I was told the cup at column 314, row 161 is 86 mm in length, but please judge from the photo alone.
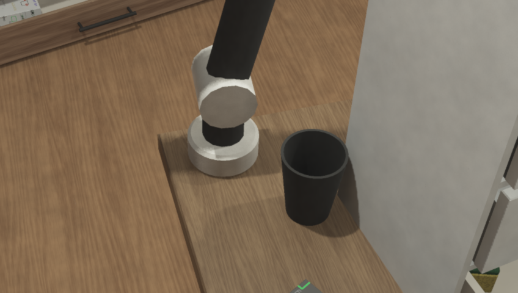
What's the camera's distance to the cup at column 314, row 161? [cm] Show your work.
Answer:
Actual size ≈ 10.4 cm
Opposite edges: (291, 219), (323, 130)
Size in the image = √((323 − 291)² + (219 − 130)²) = 95 px
Focal length ≈ 870 px
Distance = focal length × actual size / size in the image = 870 × 10.4 / 95 = 95.2 cm
